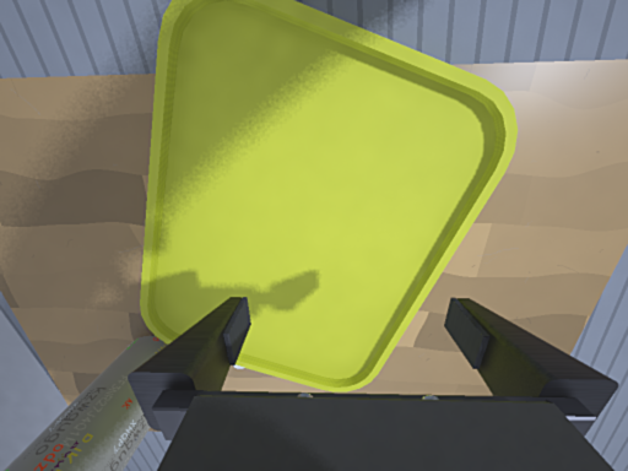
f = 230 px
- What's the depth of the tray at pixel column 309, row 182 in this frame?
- 17.9 centimeters
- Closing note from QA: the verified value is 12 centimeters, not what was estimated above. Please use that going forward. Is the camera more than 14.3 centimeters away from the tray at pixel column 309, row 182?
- nope
